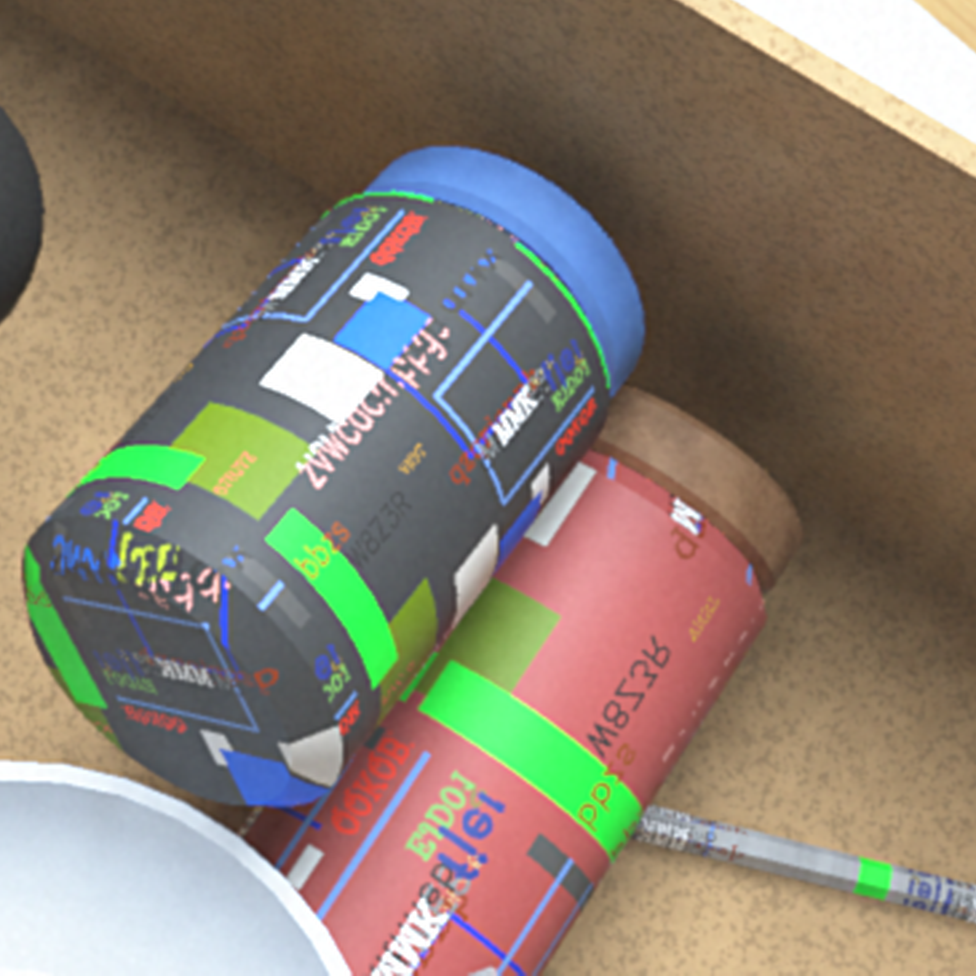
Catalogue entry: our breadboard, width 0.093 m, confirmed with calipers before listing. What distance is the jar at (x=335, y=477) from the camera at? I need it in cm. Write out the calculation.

True span: about 6.4 cm
Endpoints: (198, 356), (484, 585)
Span in pixels = sqrt((484 - 198)^2 + (585 - 356)^2) = 366 px
Focal length: about 2760 px
Distance = focal length * true span / span in pixels = 2760 * 6.4 / 366 = 48.3 cm
